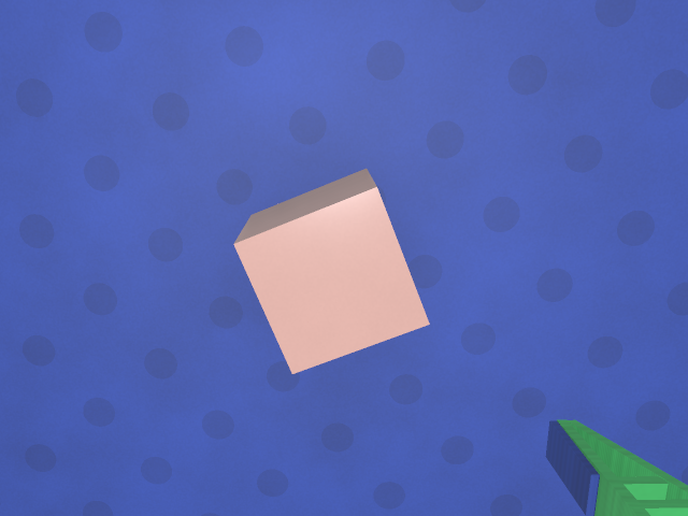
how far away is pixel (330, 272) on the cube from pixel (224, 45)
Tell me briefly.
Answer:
Somewhere around 7.7 cm.
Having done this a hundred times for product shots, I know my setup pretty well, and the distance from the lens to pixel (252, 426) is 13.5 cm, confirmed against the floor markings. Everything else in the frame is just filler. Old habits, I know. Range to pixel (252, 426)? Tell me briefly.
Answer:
It's 13.5 cm, as stated.
